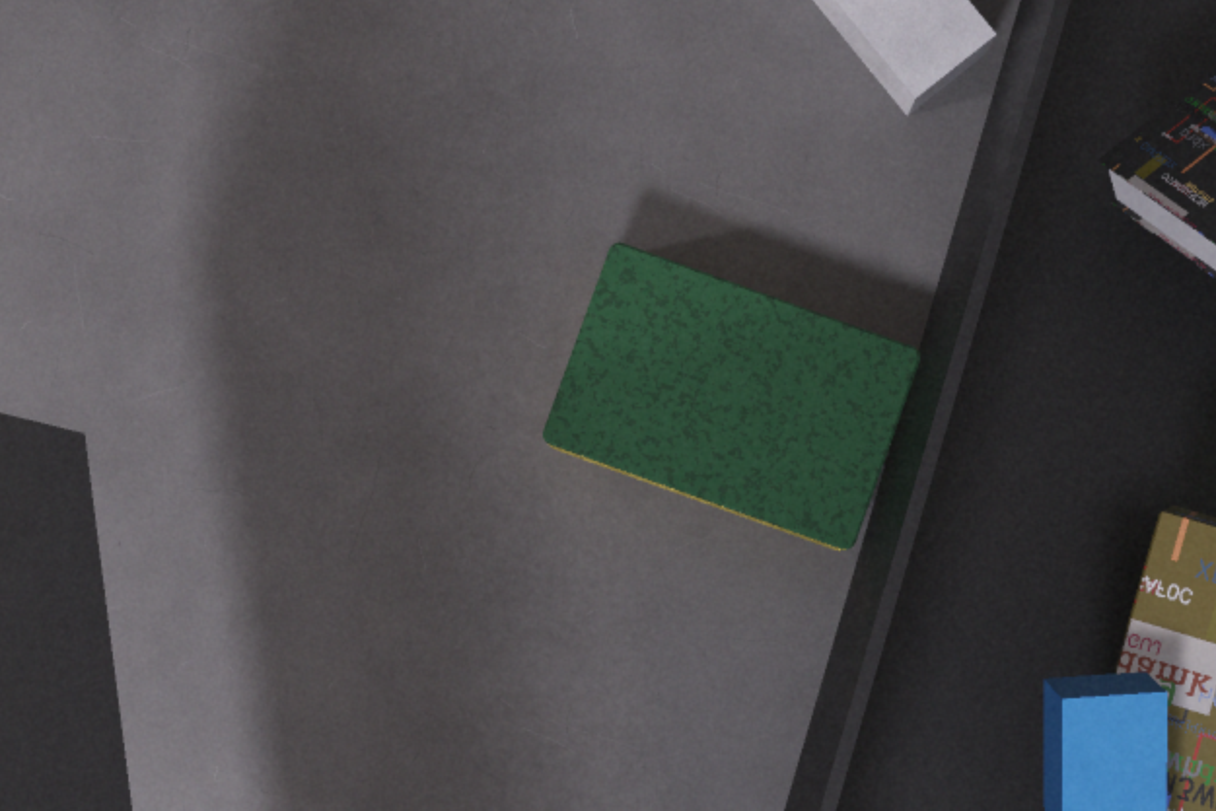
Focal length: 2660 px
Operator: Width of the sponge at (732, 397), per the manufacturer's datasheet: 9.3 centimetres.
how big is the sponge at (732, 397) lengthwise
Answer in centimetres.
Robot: 14.1 centimetres.
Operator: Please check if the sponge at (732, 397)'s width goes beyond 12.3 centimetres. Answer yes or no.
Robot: No.
